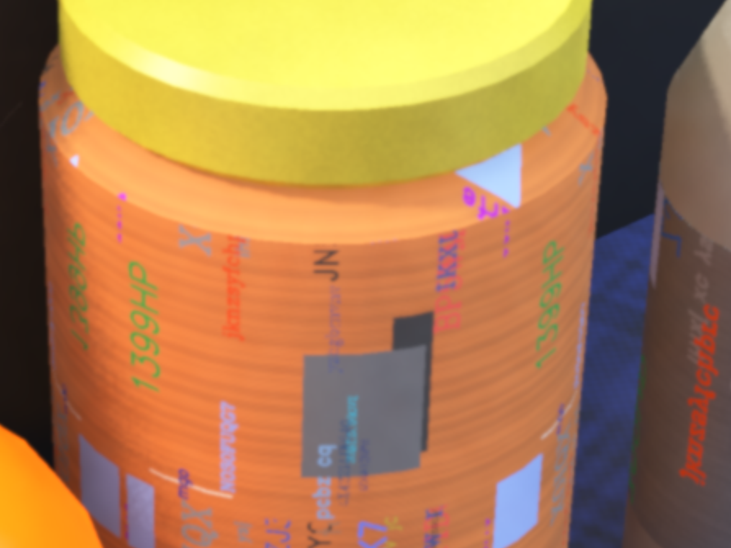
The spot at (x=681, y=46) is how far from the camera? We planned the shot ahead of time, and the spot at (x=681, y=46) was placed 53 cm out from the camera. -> 53 cm
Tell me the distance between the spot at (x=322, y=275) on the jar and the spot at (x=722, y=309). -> about 6.6 cm
